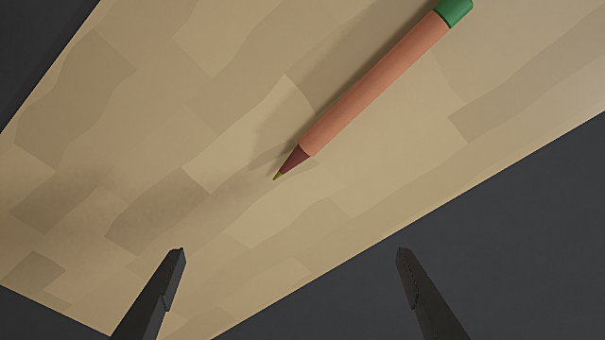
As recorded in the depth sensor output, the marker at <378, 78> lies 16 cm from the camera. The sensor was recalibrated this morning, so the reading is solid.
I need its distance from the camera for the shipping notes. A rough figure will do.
16 cm
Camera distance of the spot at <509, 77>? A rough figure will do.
About 17 cm
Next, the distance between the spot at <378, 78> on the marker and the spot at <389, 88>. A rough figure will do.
About 2 cm
